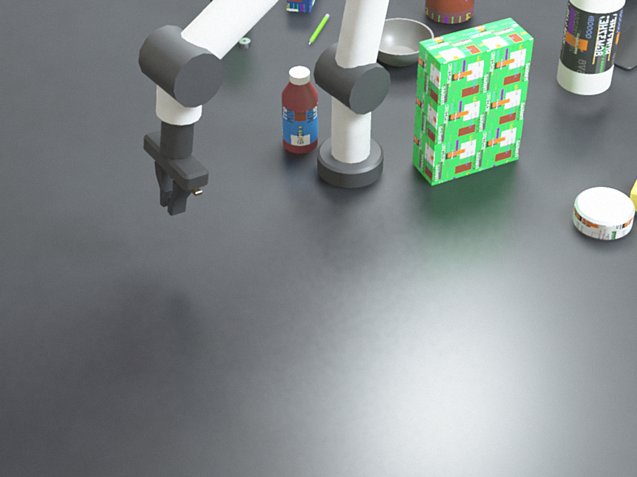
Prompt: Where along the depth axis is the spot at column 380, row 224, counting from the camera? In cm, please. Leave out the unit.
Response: 191

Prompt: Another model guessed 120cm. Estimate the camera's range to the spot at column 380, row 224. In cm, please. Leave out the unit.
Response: 191

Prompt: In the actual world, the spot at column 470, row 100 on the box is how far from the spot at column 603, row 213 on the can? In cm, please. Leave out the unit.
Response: 25

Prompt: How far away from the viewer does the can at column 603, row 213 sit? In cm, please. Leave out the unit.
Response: 188

